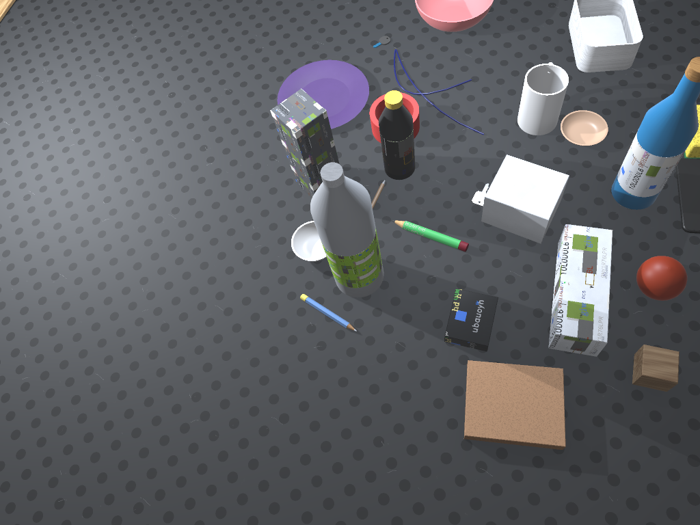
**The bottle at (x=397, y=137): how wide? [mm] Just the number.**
57

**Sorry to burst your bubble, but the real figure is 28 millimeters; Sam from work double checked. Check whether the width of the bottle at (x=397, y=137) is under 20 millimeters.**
no

